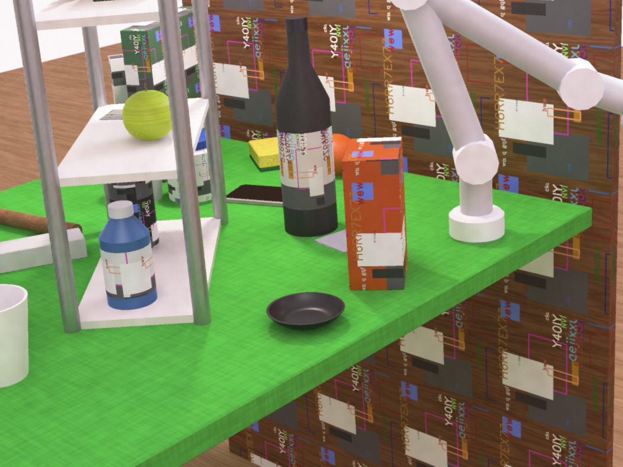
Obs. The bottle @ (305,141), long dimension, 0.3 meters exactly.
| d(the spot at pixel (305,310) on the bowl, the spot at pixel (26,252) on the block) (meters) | 0.4 |
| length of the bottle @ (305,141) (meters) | 0.3 |
